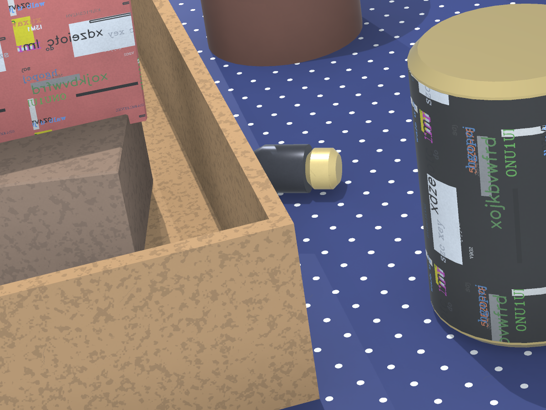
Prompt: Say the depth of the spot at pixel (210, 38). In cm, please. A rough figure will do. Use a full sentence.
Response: The spot at pixel (210, 38) has a depth from the camera of 83cm.

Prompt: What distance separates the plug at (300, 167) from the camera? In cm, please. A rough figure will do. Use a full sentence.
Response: The distance between the lens and the plug at (300, 167) is 67cm.

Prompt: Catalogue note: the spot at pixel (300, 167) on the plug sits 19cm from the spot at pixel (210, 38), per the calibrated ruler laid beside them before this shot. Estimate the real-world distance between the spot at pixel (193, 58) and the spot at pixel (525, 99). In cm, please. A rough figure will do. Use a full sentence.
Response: Going straight from the spot at pixel (193, 58) to the spot at pixel (525, 99) covers 19cm.

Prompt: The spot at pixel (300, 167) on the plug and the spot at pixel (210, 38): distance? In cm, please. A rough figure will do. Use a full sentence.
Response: Measured point to point, the spot at pixel (300, 167) on the plug and the spot at pixel (210, 38) are 19cm apart.

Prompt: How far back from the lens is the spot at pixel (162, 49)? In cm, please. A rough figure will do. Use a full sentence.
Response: Measured from the camera, the spot at pixel (162, 49) is 75cm away.

